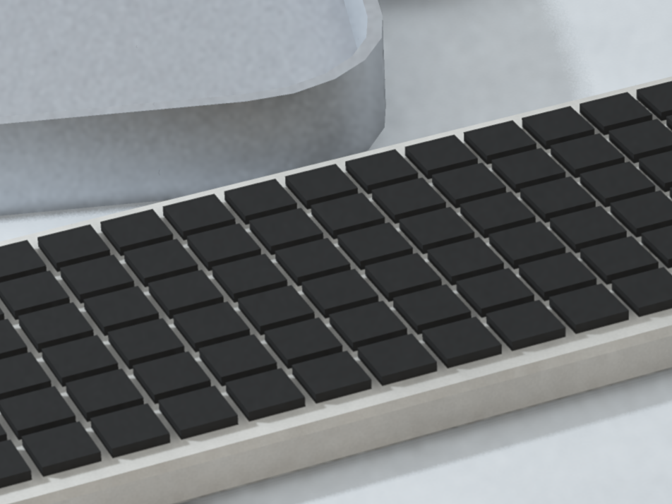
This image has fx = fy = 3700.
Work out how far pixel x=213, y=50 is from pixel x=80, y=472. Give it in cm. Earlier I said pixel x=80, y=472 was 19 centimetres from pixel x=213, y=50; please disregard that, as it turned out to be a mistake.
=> 25.5 centimetres
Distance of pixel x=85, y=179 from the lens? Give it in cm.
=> 108.9 centimetres
